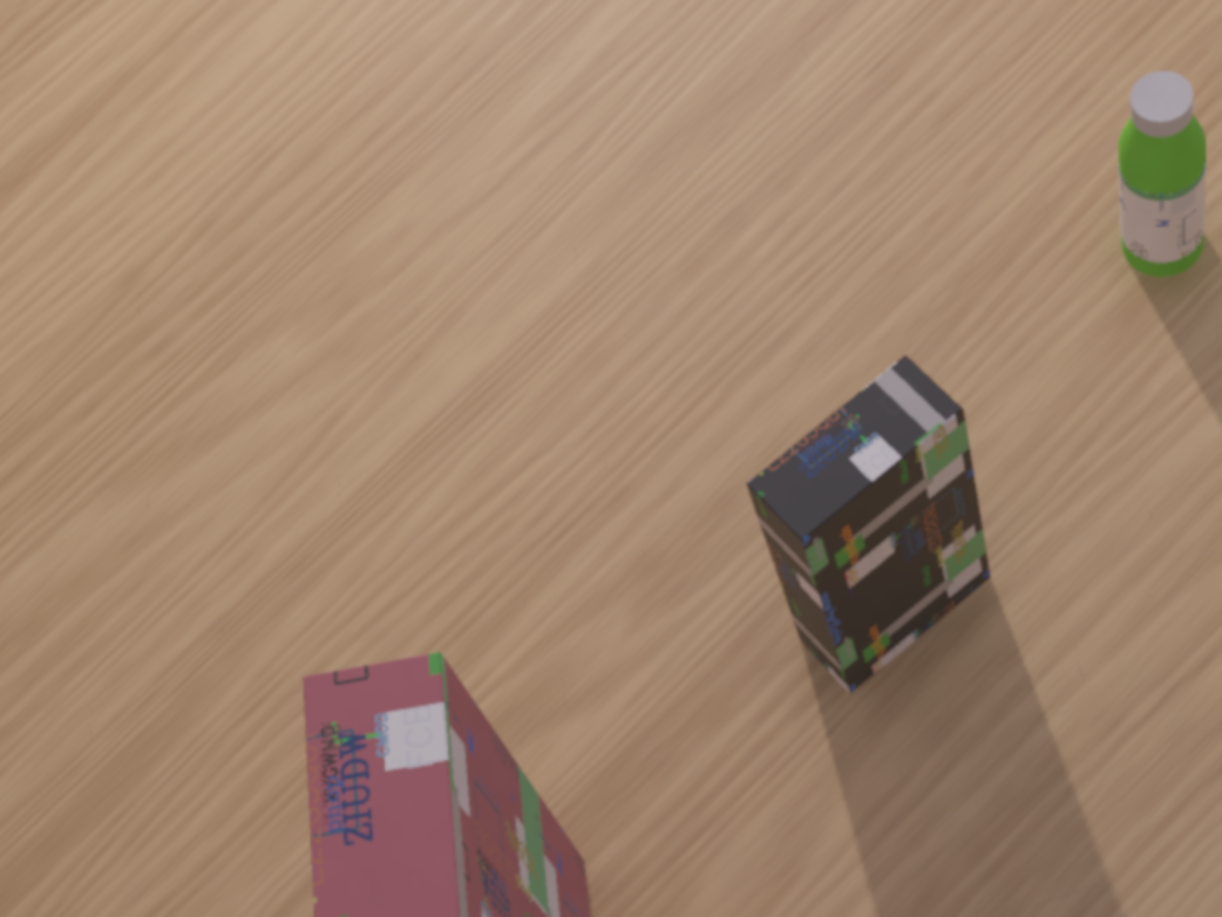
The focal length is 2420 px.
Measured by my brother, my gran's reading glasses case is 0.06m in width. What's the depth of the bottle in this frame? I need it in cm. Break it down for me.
Physical size: about 4.2 cm
Endpoints: (1120, 174), (1205, 174)
Apparent size = 1205 - 1120 = 85 px
Distance from the camera = focal length * physical size / apparent size = 2420 * 4.2 / 85 = 119.6 cm
